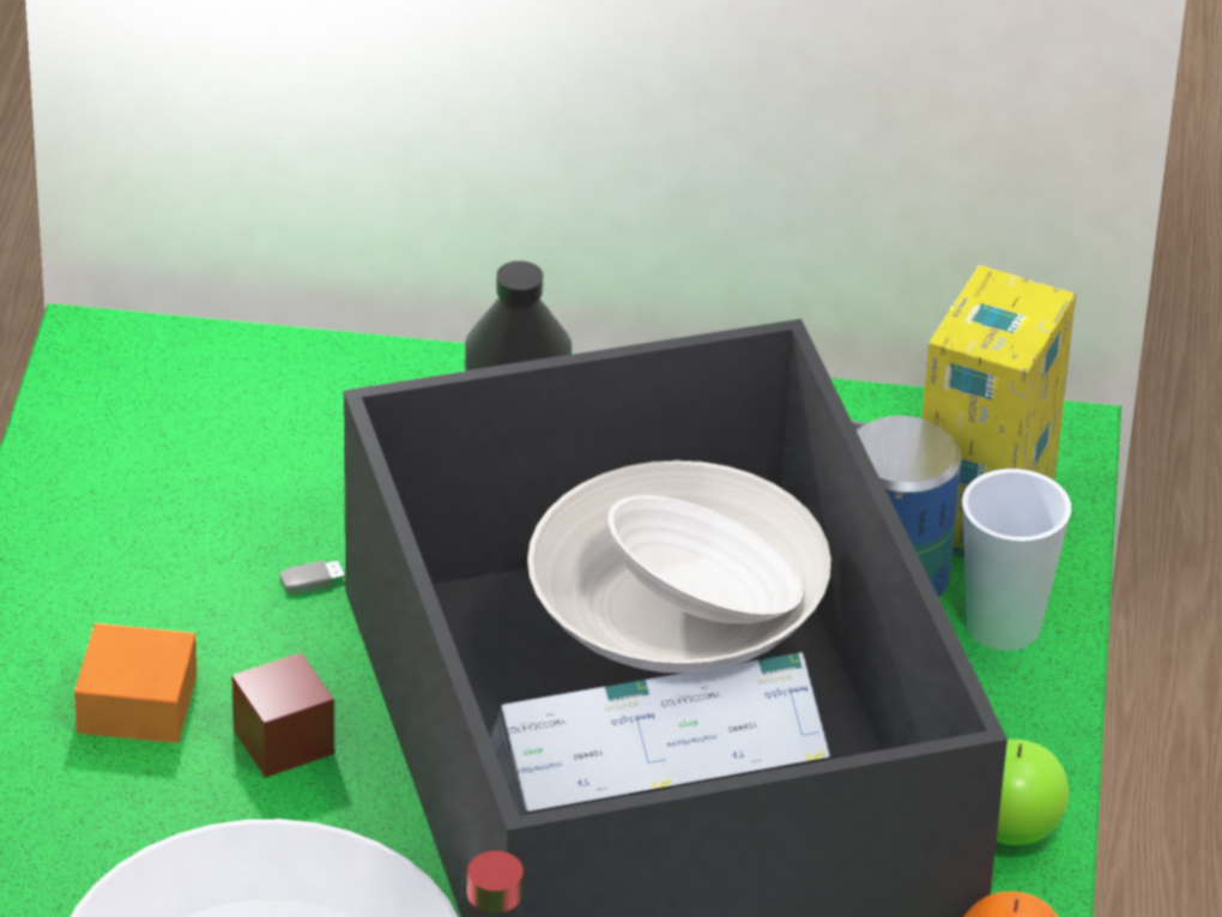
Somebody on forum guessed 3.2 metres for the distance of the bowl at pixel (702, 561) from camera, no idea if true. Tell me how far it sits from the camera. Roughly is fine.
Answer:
3.1 metres
